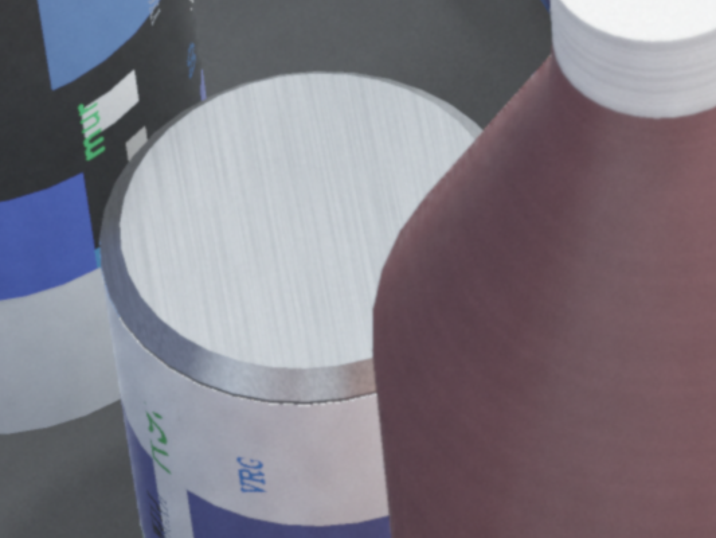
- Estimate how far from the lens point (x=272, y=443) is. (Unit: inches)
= 42.1
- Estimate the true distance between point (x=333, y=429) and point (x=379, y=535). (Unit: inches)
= 1.3
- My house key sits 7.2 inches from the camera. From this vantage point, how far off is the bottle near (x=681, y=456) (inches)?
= 34.2
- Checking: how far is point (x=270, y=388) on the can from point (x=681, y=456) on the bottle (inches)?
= 7.9
